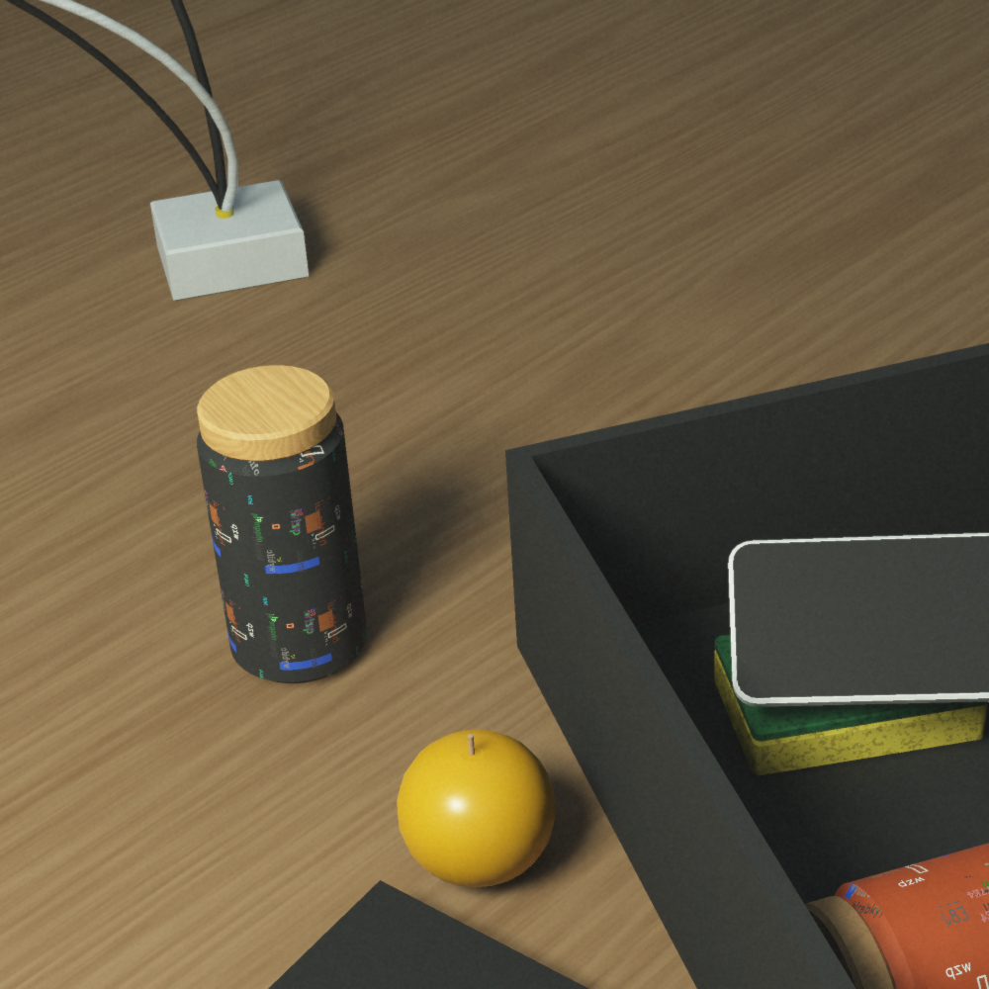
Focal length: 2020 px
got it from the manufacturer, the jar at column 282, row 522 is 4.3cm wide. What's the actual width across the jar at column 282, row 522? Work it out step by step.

Real span: about 4.3 cm (your figure)
There's nothing to calculate: the width is 4.3 cm.
